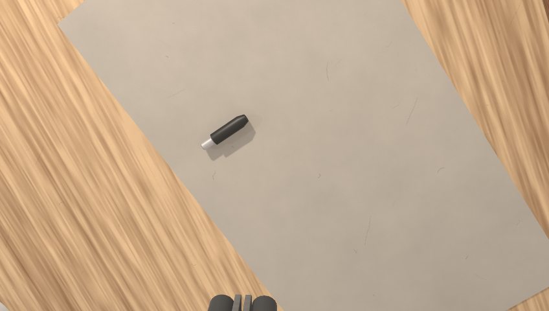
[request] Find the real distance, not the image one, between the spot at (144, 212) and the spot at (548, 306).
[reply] 442 millimeters
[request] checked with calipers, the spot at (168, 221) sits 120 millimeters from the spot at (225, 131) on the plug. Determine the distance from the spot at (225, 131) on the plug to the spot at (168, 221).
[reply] 120 millimeters
